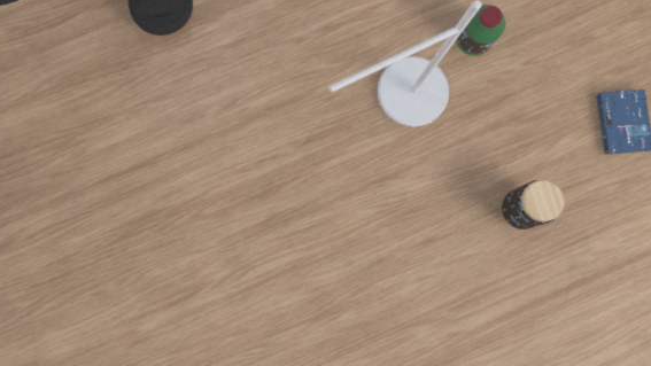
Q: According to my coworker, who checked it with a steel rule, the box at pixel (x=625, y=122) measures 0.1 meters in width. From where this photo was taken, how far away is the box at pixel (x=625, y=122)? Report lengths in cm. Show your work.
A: Actual size = 10.0 cm (from the question)
Edges: (600, 125), (649, 118)
Size in pixels = √((649 − 600)² + (125 − 118)²) = 49 px
Focal length ≈ 1090 px
Depth = focal length × actual size ÷ size in pixels = 1090 × 10.0 ÷ 49 = 222.4 cm
